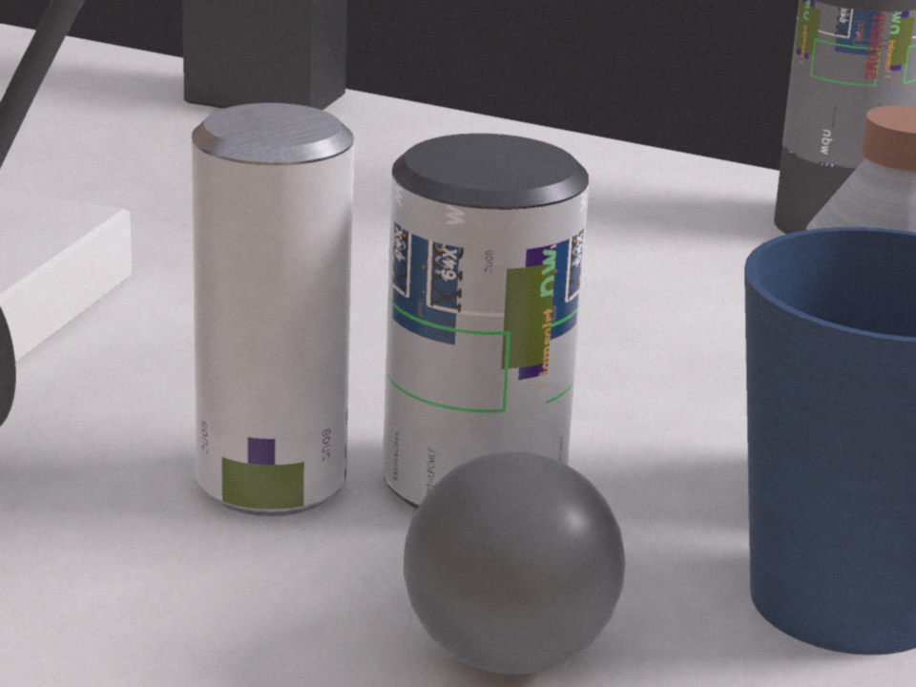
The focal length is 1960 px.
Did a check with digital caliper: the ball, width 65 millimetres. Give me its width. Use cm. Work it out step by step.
Real size = 6.5 cm (as stated)
So the width is 6.5 cm.
